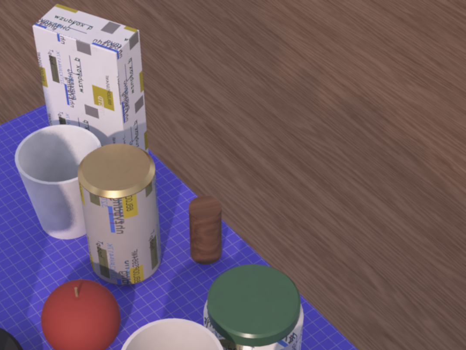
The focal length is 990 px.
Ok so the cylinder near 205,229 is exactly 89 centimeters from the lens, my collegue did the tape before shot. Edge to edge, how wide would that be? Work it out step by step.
Distance = 89.0 cm (from the question)
Endpoints: (189, 230), (221, 230)
Size in the image = 221 − 189 = 32 px
Real size = distance × size in the image / focal length = 89.0 × 32 / 990 = 2.9 cm
